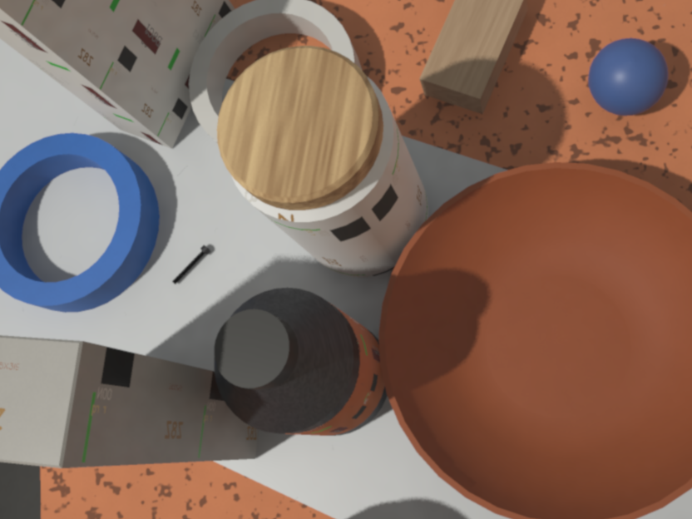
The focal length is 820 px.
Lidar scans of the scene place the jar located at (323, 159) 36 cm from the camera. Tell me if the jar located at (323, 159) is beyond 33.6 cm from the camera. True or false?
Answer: true
